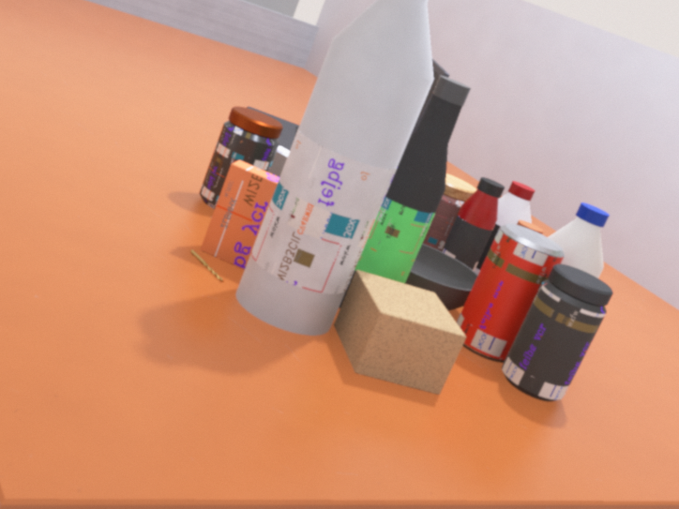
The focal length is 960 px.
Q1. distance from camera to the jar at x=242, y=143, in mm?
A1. Approximately 1008 mm.

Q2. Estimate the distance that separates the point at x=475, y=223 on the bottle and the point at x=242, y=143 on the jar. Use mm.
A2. Approximately 284 mm.

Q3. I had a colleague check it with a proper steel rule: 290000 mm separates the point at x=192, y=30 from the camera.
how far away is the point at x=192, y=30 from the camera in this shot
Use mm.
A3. That 290000 mm doesn't fit this picture. I'd estimate 2266 mm.

